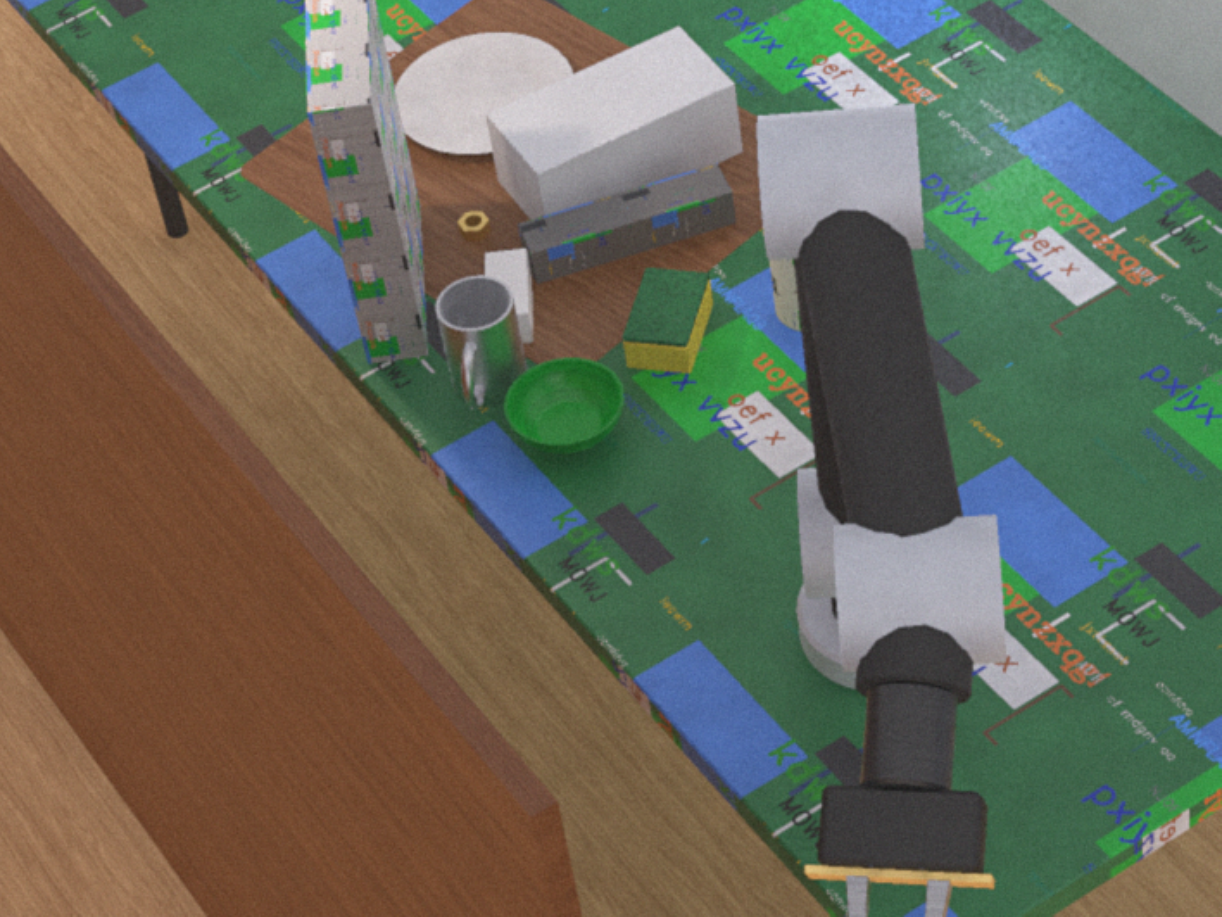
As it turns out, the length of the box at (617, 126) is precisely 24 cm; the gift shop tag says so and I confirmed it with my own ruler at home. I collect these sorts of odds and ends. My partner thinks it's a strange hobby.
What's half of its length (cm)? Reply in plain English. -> That comes to 12 cm.
